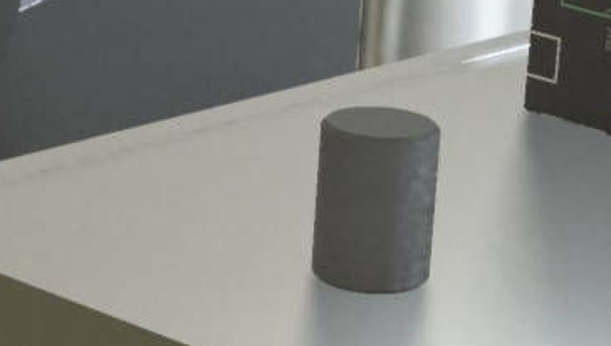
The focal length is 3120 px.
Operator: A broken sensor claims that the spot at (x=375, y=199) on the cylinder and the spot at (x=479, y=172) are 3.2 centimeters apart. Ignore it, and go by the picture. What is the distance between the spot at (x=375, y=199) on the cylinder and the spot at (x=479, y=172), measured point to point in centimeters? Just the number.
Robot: 10.1
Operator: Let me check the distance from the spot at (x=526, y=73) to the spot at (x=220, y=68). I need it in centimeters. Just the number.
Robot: 95.7
